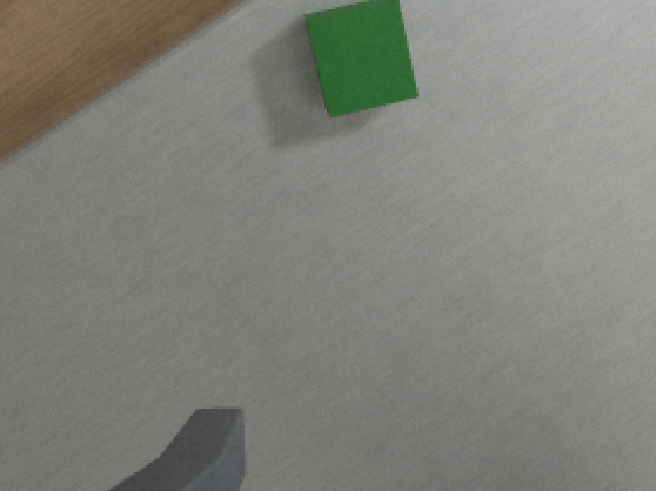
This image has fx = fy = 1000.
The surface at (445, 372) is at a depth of 45.1 cm.
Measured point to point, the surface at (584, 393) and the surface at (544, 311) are 4.7 cm apart.
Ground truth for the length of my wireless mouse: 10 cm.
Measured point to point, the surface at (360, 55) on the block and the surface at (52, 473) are 22.3 cm apart.
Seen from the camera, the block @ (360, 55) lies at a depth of 37.8 cm.
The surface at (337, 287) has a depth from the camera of 43.2 cm.
